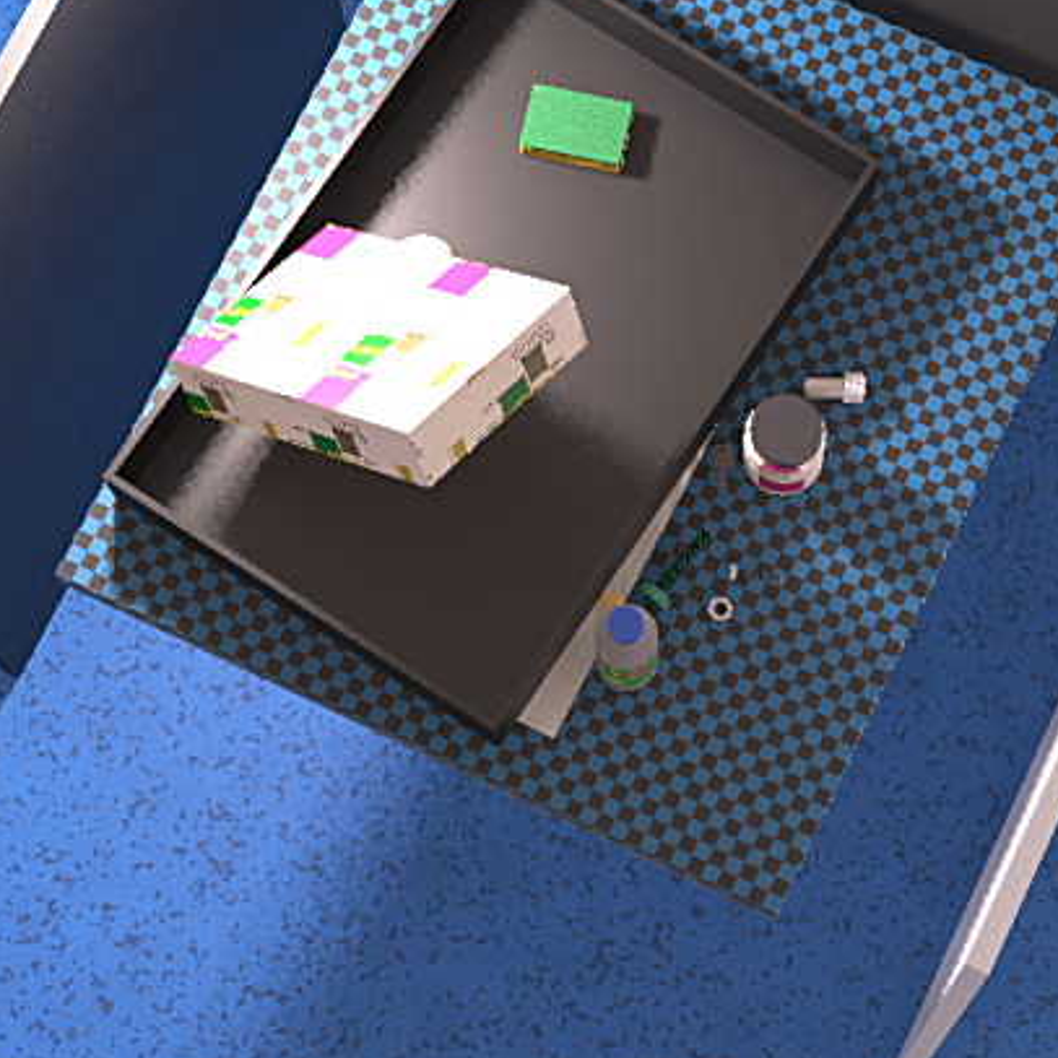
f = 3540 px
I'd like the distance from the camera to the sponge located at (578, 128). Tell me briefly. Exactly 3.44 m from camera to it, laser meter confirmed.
Depth: 3.44 m.
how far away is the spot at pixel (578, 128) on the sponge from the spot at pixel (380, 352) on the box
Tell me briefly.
0.39 m
